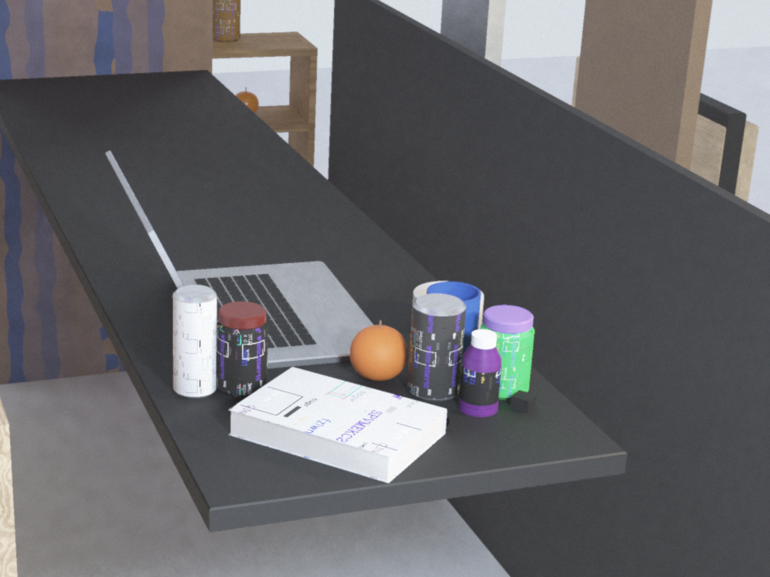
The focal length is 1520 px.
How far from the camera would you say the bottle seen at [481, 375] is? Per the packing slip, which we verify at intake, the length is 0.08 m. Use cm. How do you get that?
Actual size ~ 8.0 cm (given)
Opposite edges: (477, 416), (484, 329)
Apparent size = sqrt((484 - 477)**2 + (416 - 329)**2) = 87 px
Depth = focal length * actual size / apparent size = 1520 * 8.0 / 87 = 139.8 cm
